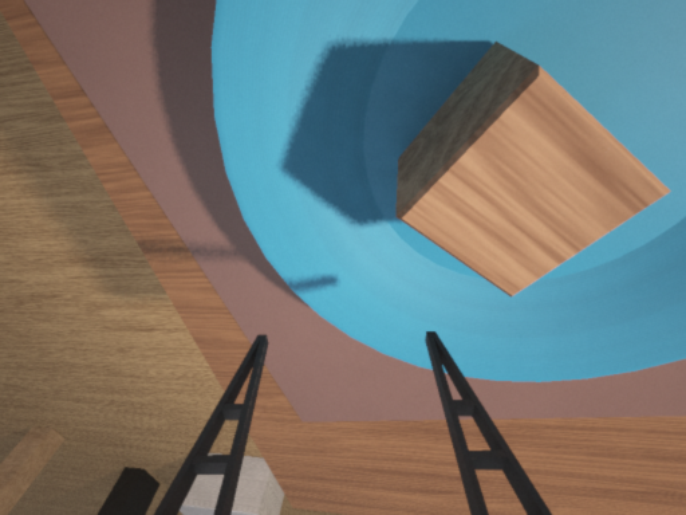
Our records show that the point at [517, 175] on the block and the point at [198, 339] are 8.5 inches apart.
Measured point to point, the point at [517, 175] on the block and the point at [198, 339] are 8.5 inches apart.
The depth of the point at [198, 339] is 9.2 inches.
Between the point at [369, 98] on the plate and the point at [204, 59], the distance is 2.4 inches.
